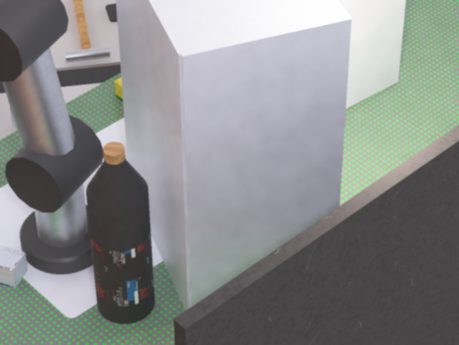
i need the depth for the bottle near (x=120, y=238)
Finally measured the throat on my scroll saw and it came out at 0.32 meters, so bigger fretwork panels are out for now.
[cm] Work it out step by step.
True size: about 8.5 cm
Edge pixels: (90, 235), (150, 230)
Size in the image = sqrt((150 - 90)^2 + (235 - 230)^2) = 60 px
Focal length: about 1440 px
Depth = focal length * true size / size in the image = 1440 * 8.5 / 60 = 204.0 cm
